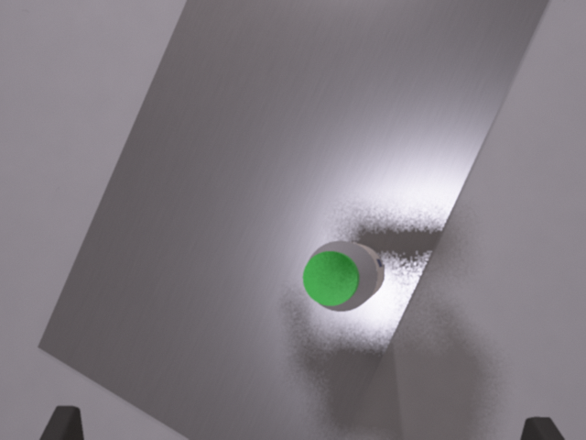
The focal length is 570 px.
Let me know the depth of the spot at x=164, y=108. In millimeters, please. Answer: 499 mm
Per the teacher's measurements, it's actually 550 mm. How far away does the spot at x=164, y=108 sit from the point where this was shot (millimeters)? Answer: 550 mm
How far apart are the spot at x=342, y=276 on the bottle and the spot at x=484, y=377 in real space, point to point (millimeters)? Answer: 203 mm
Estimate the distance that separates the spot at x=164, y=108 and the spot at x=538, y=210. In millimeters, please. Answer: 346 mm
